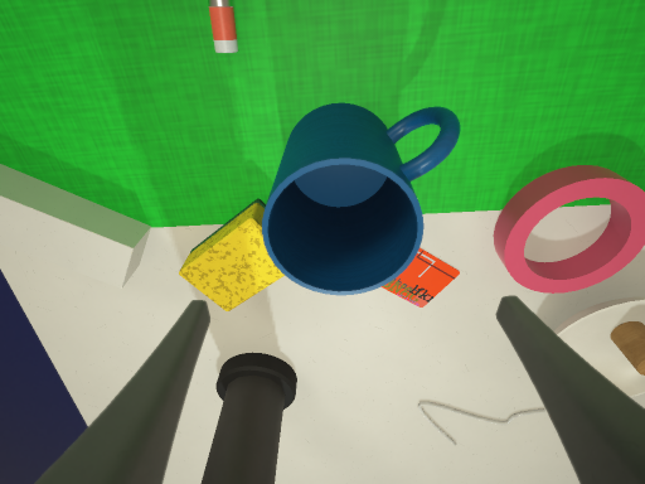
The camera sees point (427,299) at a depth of 13.7 inches.
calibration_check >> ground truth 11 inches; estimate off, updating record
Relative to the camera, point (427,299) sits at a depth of 11 inches.
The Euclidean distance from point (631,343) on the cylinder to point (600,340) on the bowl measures 1 inch.
